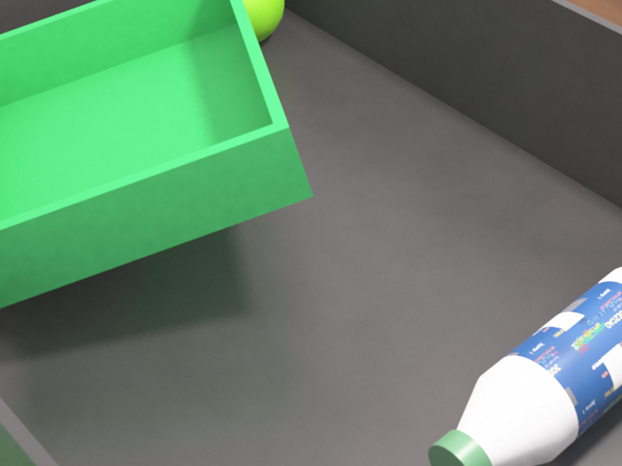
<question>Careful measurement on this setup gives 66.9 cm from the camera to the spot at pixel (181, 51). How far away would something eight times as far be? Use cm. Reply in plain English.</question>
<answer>That comes to 535.2 cm.</answer>
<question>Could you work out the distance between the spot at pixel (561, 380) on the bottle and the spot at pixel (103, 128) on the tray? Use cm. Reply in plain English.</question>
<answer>It comes to 30.2 cm.</answer>
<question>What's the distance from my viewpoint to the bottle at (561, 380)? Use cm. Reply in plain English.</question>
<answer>The camera is 49.6 cm from the bottle at (561, 380).</answer>
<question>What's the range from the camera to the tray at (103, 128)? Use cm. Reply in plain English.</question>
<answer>It's 63.2 cm away.</answer>
